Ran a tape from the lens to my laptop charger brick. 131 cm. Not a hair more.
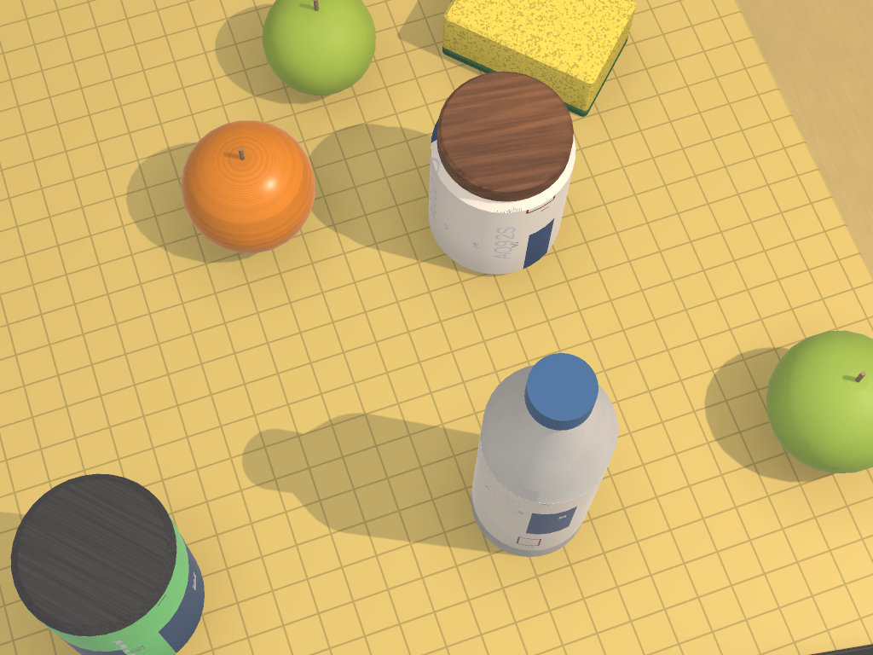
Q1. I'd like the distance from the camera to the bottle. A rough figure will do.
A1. Seen from the camera, the bottle lies at a depth of 65 cm.

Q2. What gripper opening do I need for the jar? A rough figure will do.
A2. Edge to edge, the jar spans 7 cm.

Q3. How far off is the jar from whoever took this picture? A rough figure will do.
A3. The jar is at a depth of 75 cm.

